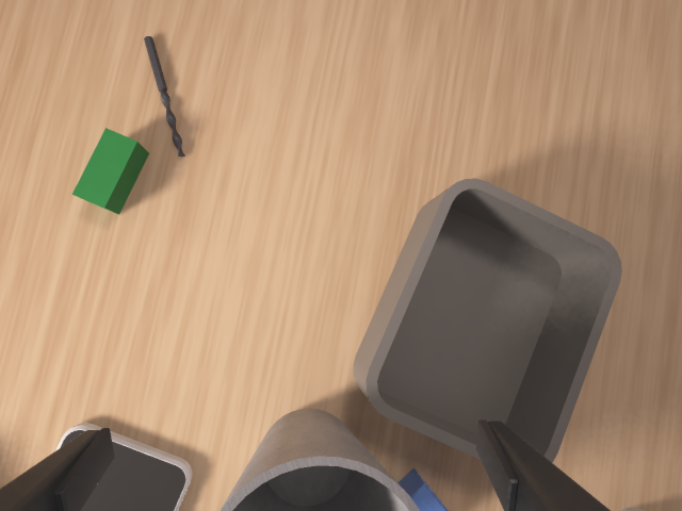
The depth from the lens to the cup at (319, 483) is 252mm.
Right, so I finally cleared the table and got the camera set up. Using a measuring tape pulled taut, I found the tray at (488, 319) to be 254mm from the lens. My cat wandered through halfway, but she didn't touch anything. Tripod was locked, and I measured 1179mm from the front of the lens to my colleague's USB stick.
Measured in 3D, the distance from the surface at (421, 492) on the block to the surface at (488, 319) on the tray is 97mm.
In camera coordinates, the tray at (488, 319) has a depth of 254mm.
